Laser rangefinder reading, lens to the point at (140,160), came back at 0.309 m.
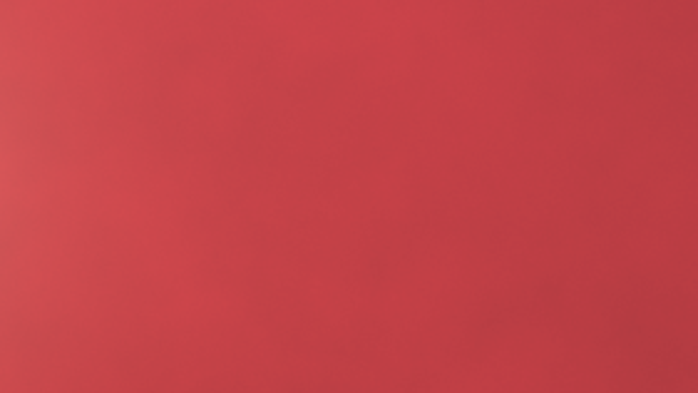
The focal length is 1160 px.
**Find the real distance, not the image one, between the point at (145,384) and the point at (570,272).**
0.115 m

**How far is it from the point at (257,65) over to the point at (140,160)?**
Straight line: 0.04 m.

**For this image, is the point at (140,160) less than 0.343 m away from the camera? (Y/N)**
Y.

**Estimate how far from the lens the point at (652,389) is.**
It's 0.307 m away.

